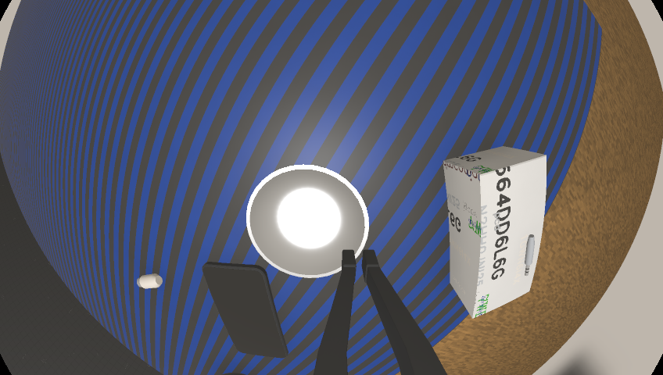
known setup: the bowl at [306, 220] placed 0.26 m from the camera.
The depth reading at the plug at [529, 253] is 0.177 m.
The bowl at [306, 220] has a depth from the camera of 0.26 m.
